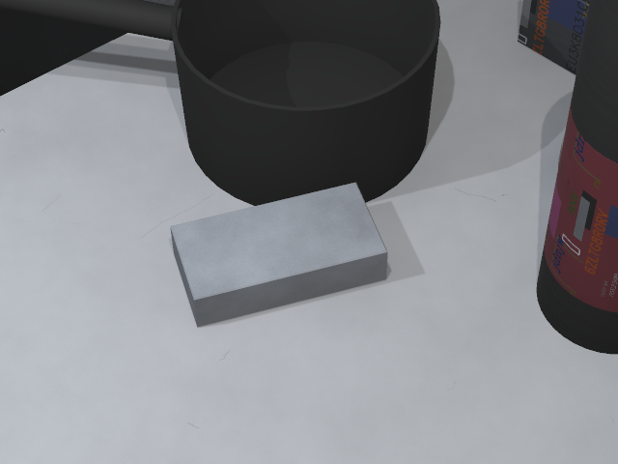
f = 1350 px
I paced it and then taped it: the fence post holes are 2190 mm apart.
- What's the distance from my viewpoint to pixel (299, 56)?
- Approximately 964 mm.
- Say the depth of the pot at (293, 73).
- Approximately 952 mm.
